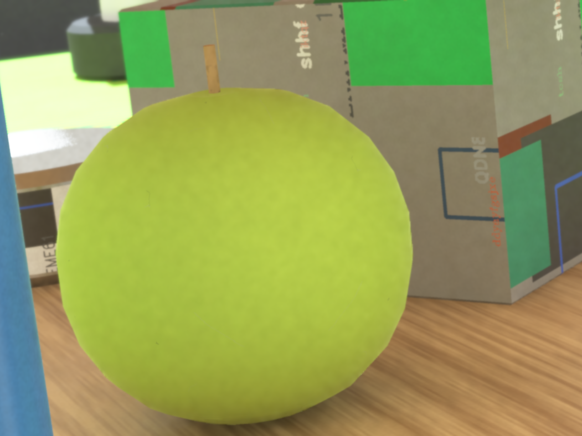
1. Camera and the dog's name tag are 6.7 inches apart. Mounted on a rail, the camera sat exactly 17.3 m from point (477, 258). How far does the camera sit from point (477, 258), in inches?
It looks closer to 17.3 inches, so I'd double-check that 17.3 m.
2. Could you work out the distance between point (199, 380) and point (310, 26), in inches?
I'd say 5.4 inches.
